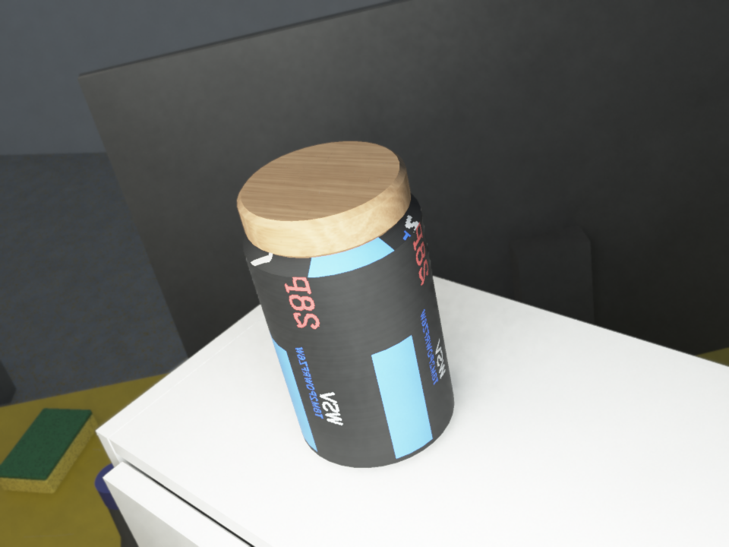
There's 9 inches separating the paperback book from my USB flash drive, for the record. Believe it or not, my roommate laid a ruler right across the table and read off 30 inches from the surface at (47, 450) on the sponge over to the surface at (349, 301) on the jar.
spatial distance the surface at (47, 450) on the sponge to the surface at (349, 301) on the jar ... 30 inches
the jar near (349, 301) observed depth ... 12 inches
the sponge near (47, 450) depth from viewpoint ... 37 inches
